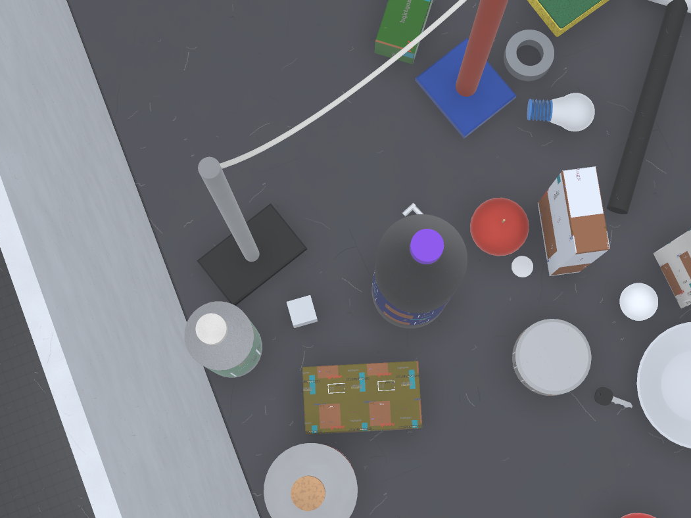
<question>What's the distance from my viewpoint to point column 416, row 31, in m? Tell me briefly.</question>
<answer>Point column 416, row 31 sits about 1.39 metres away.</answer>
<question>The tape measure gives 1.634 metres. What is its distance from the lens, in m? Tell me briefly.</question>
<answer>I'll go with the given 1.634 metres.</answer>
